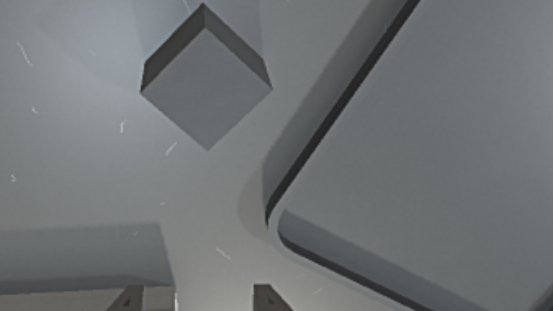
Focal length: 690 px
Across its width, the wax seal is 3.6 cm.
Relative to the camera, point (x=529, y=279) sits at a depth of 46.7 cm.
